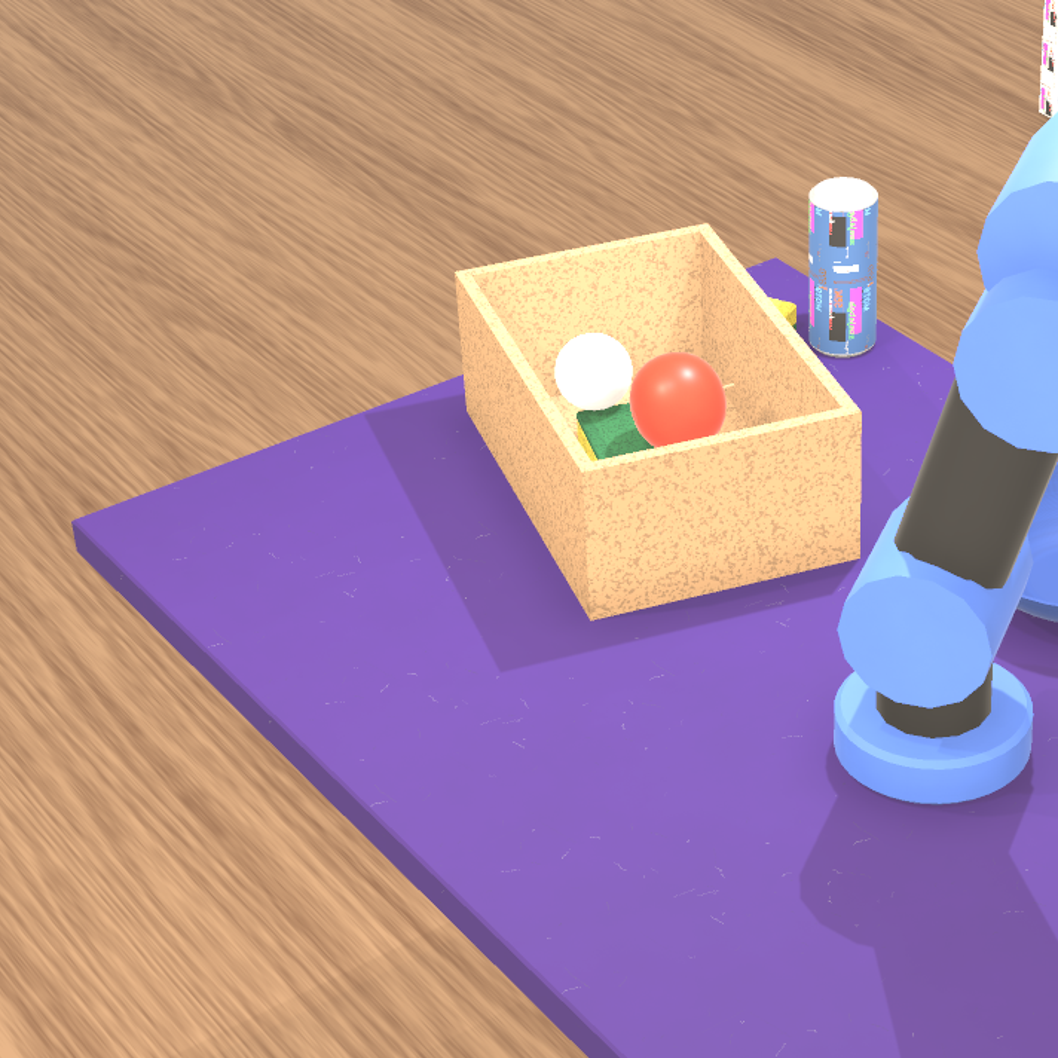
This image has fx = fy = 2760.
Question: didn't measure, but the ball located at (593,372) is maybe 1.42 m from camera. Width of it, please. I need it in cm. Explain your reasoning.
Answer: Distance from the camera: about 200.8 cm
Opposite edges: (559, 354), (628, 389)
Apparent size = sqrt((628 - 559)^2 + (389 - 354)^2) = 77 px
Actual size = distance from the camera * apparent size / focal length = 200.8 * 77 / 2760 = 5.6 cm
